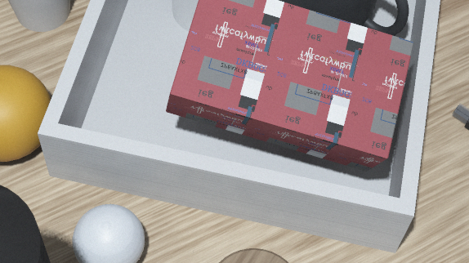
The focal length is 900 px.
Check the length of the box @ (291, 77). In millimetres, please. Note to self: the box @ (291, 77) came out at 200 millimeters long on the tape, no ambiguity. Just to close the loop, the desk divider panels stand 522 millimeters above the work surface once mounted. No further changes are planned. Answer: 200 mm.
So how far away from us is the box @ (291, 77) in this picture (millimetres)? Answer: 809 mm.
